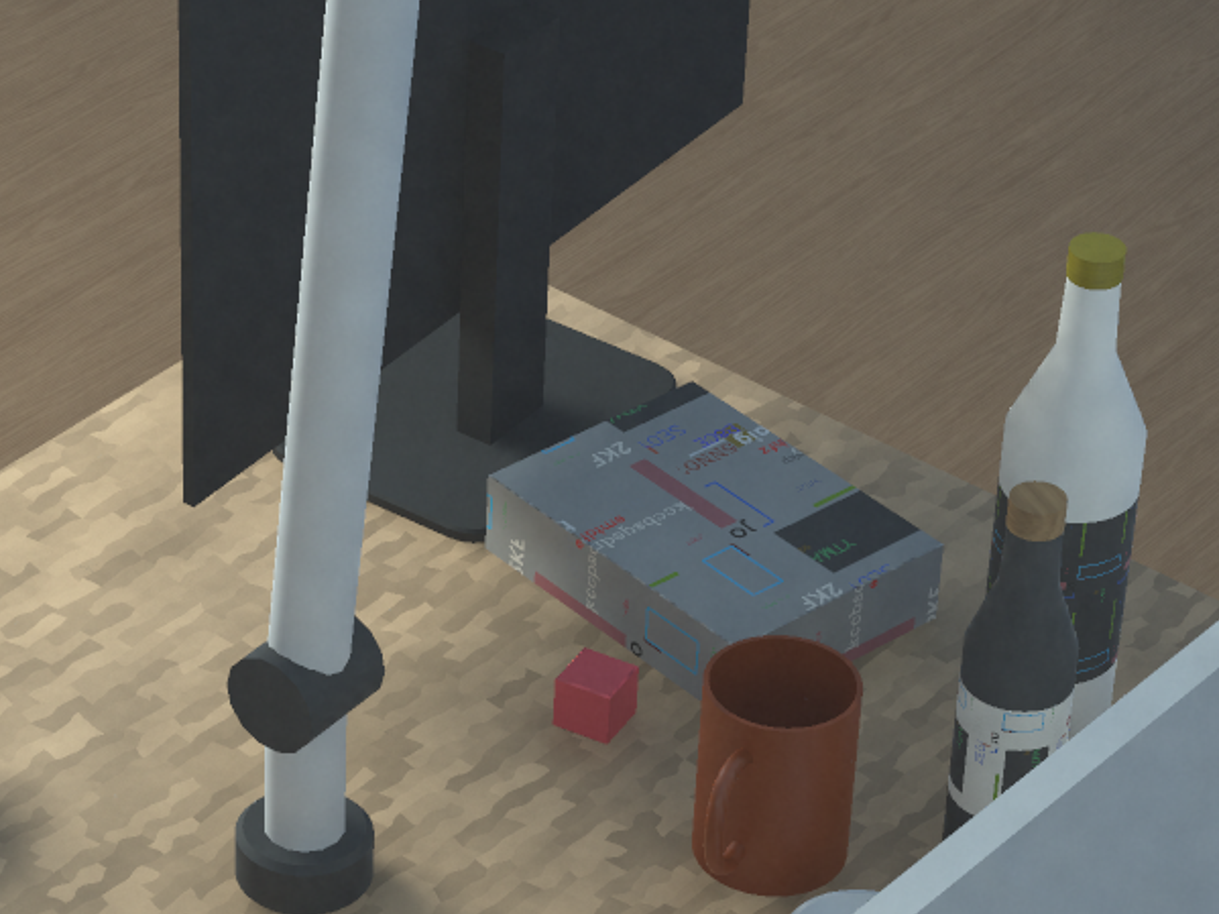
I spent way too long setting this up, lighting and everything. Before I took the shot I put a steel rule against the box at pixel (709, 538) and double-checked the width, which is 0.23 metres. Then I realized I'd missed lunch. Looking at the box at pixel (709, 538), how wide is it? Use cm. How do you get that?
True span ≈ 23.0 cm (your figure)
No estimate is needed, so the answer is 23.0 cm.
